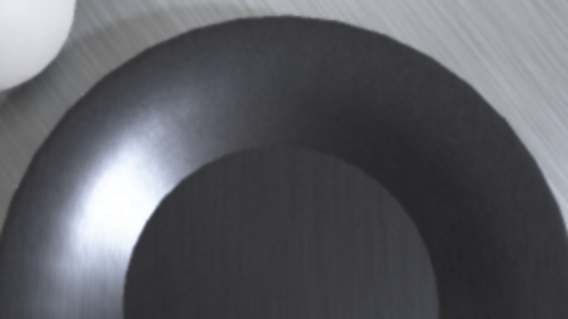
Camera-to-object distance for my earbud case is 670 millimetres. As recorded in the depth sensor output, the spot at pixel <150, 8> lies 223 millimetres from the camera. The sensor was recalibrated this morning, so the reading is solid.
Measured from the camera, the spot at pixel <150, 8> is 223 millimetres away.
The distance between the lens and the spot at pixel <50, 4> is 182 millimetres.
